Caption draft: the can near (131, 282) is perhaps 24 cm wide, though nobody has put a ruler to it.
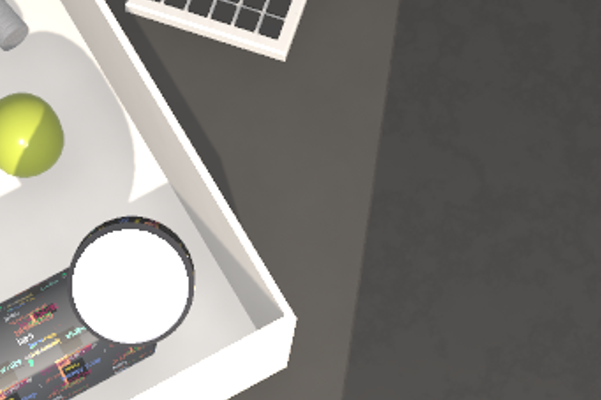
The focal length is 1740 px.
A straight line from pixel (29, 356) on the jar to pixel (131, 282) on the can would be 9.3 cm long.
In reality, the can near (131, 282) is 8.4 cm wide.
